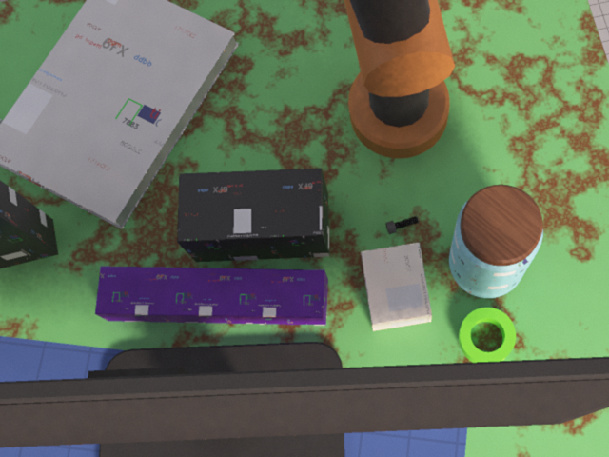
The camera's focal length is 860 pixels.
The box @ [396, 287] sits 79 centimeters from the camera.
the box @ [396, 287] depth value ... 79 centimeters
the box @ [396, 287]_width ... 5.4 centimeters
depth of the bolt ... 83.3 centimeters
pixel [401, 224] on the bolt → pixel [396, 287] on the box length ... 7.2 centimeters
